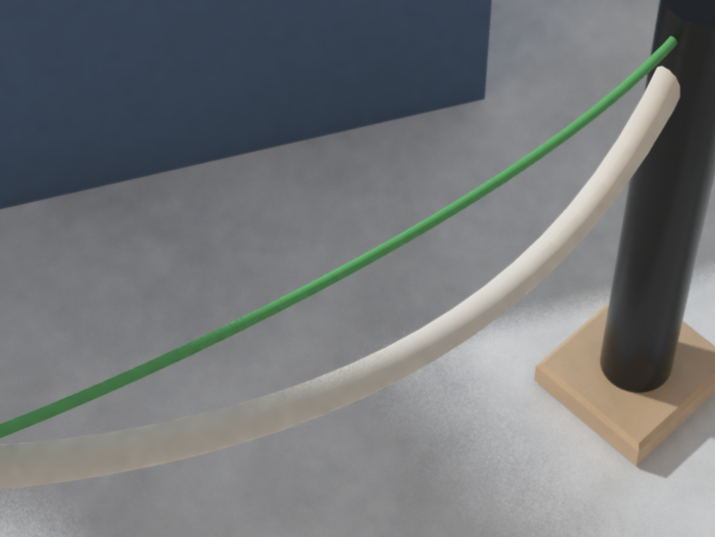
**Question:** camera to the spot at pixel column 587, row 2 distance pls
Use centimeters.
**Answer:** approximately 100.1 cm

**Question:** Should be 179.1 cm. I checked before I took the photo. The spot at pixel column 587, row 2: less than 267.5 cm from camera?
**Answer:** yes

